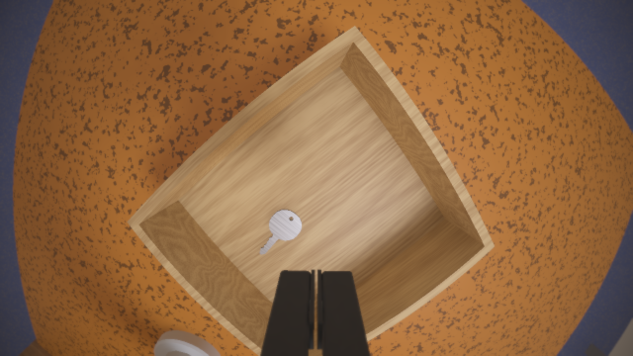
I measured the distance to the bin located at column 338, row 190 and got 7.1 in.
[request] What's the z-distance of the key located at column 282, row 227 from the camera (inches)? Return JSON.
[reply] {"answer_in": 7.1}
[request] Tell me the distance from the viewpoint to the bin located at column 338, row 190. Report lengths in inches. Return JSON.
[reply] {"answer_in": 7.1}
